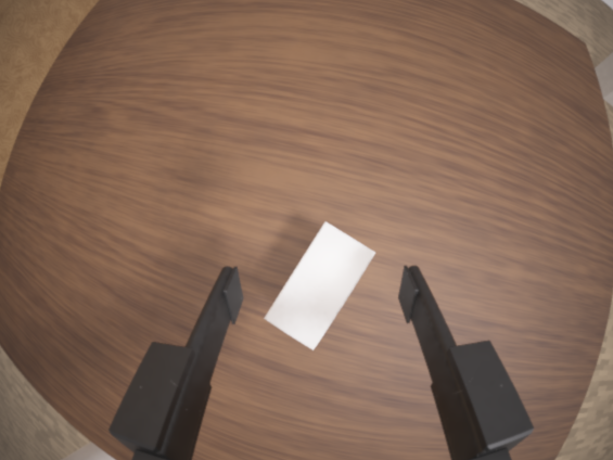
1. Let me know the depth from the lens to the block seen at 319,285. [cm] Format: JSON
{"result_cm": 17}
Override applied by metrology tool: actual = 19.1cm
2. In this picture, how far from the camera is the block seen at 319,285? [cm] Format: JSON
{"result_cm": 19.1}
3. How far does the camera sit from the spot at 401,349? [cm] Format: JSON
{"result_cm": 23.9}
